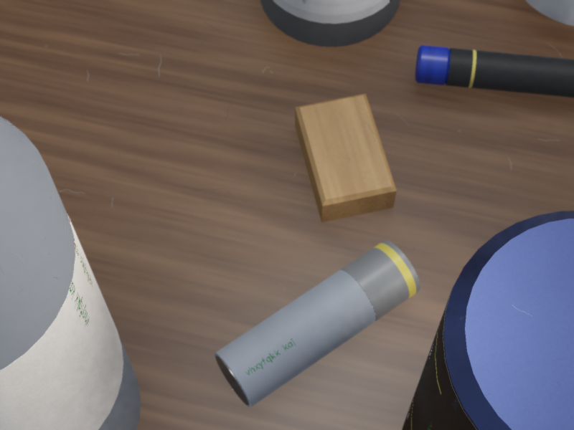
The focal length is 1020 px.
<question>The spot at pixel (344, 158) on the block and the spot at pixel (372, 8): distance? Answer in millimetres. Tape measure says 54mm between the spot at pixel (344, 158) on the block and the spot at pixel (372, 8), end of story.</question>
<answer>54</answer>
